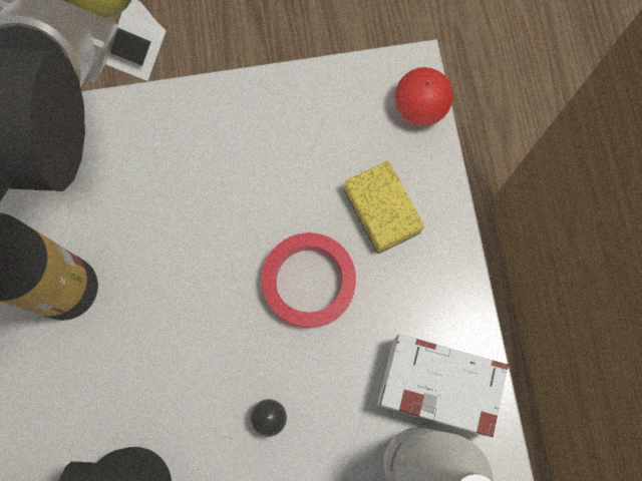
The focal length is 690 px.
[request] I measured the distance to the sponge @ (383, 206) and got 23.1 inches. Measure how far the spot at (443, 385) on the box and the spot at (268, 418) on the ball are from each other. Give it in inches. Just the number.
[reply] 5.4
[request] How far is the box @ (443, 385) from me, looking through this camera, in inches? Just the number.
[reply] 20.9
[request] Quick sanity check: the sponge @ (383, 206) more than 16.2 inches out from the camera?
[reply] yes
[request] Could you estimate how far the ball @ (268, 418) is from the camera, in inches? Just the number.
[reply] 21.3
